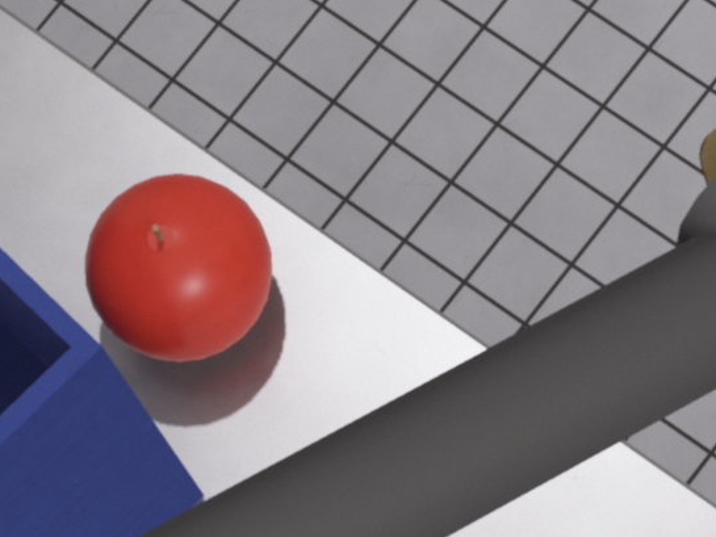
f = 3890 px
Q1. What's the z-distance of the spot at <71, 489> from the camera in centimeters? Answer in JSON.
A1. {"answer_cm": 131.3}

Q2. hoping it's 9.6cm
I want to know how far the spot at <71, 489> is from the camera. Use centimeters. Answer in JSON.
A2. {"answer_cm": 131.3}

